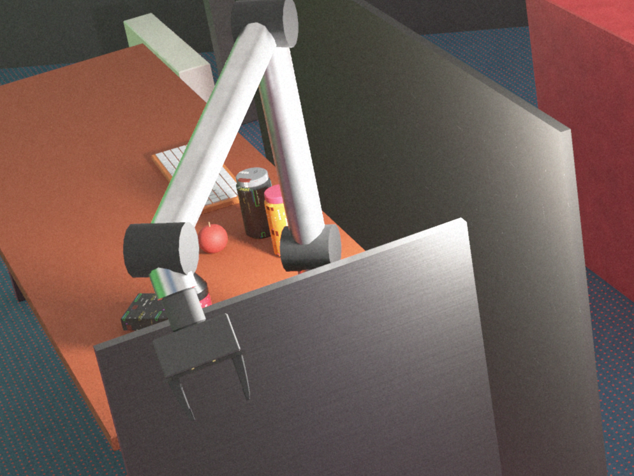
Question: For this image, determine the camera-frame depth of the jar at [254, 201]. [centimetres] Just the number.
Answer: 347

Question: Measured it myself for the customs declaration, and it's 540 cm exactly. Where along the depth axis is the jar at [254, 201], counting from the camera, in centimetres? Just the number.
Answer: 540

